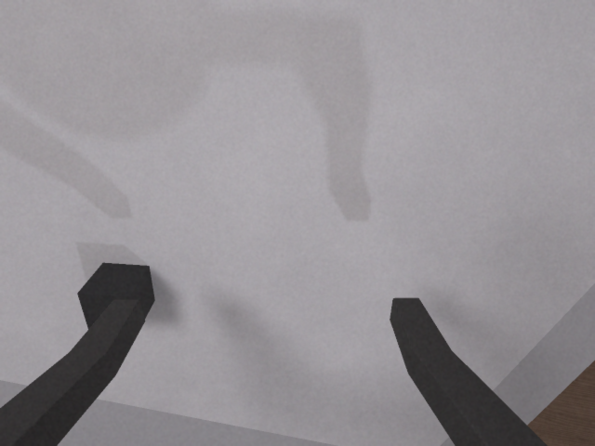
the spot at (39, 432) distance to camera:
3 in
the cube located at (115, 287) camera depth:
5.5 in
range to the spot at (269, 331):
6.7 in
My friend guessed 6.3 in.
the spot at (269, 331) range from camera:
6.7 in
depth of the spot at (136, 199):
5.4 in
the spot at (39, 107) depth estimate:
4.7 in
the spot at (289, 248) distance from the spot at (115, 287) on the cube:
2.8 in
